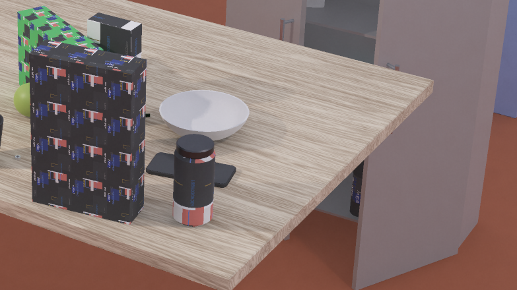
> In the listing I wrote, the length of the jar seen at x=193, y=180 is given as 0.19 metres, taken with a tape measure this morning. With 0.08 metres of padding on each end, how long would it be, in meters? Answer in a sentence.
Going by the figure you gave, it's 0.35 metres.
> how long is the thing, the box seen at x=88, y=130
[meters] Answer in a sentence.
It's 0.36 metres long.
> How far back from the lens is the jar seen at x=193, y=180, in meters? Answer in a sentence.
The camera is 3.06 metres from the jar seen at x=193, y=180.
